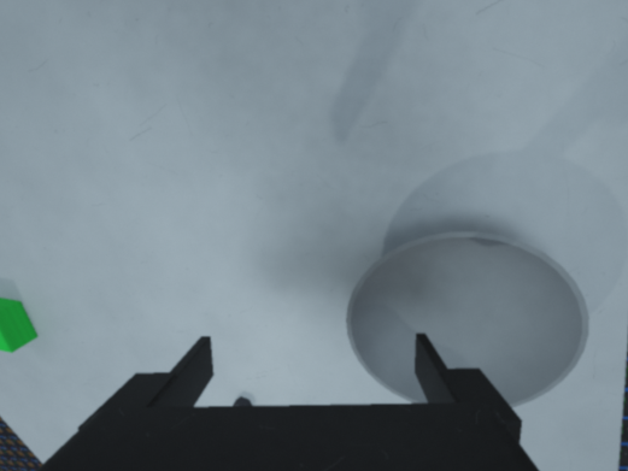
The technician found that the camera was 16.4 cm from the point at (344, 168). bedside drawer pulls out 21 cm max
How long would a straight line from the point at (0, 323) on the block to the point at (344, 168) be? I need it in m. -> Approximately 0.369 metres
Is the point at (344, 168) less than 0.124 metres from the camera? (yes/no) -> No
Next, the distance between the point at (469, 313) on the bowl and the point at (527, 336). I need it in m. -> Approximately 0.034 metres
